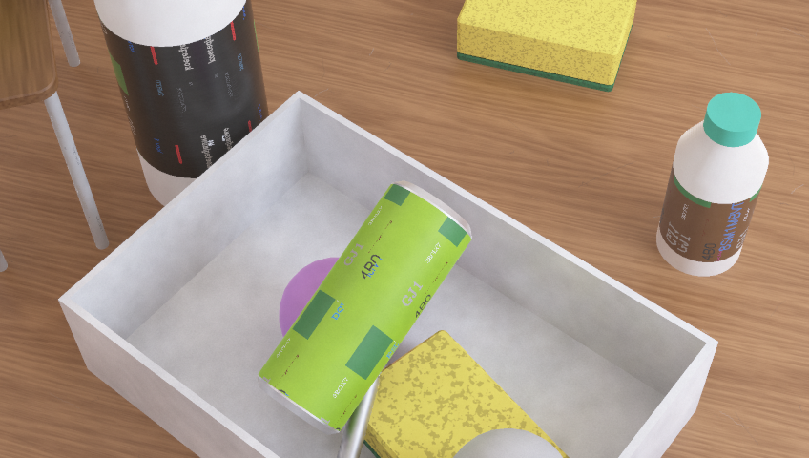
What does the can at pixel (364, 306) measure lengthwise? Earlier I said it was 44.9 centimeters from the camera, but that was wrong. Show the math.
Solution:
Distance from the camera: about 65.4 cm
Opposite edges: (292, 412), (440, 201)
Span in the image = sqrt((440 - 292)^2 + (412 - 201)^2) = 258 px
Focal length: about 1270 px
Real span = distance from the camera * span in the image / focal length = 65.4 * 258 / 1270 = 13.3 cm
